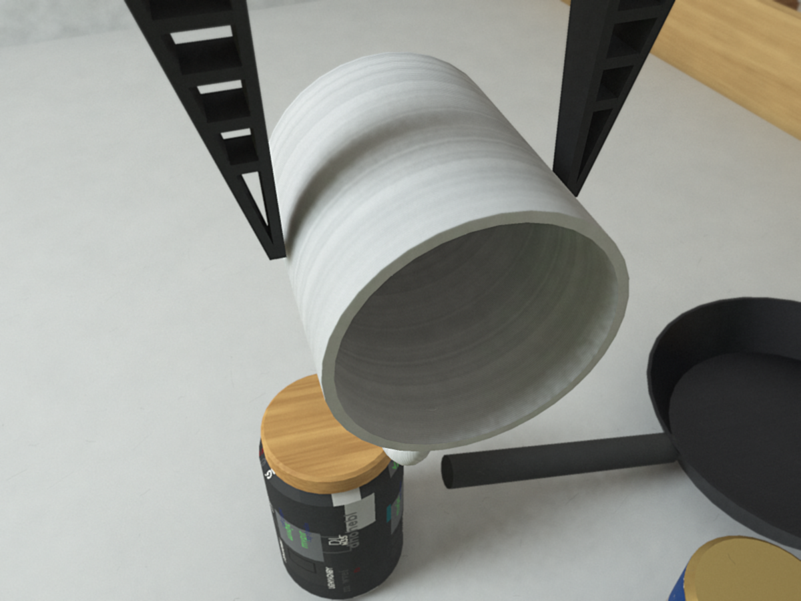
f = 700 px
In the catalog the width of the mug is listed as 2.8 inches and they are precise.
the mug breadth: 2.8 inches
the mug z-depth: 8.7 inches
